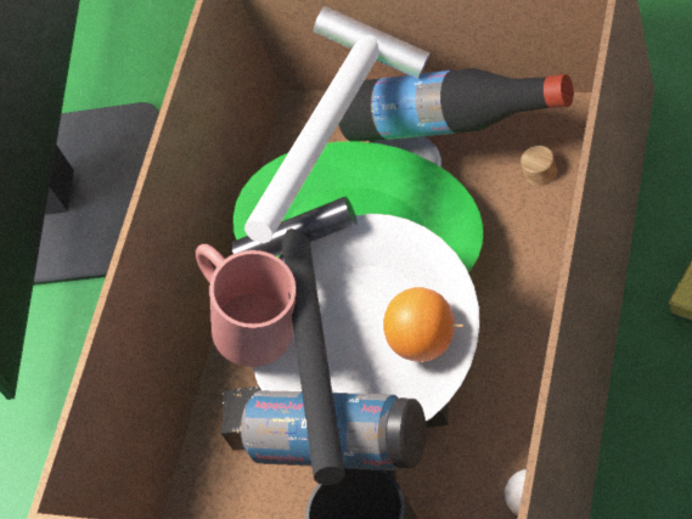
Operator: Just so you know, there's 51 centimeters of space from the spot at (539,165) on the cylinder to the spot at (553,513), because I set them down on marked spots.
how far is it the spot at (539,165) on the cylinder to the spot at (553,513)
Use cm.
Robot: 51 centimeters
